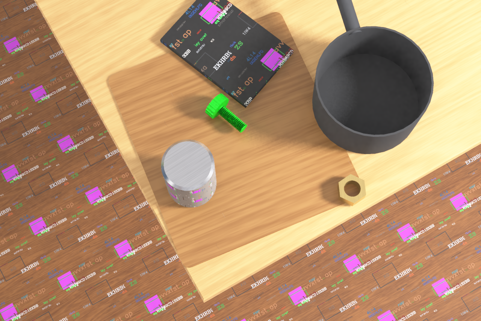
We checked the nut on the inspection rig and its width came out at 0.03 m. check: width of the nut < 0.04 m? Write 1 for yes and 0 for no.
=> 1
